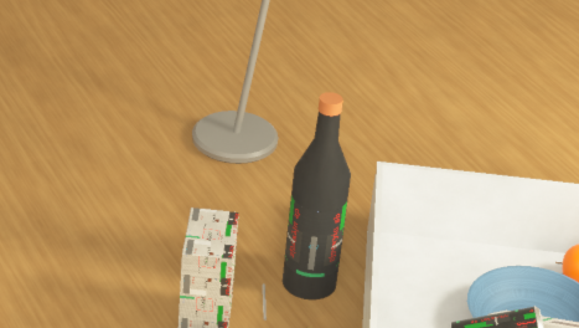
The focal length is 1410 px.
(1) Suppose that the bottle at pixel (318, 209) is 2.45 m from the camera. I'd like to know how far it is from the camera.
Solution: 2.45 m
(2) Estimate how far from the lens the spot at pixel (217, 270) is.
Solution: approx. 2.33 m
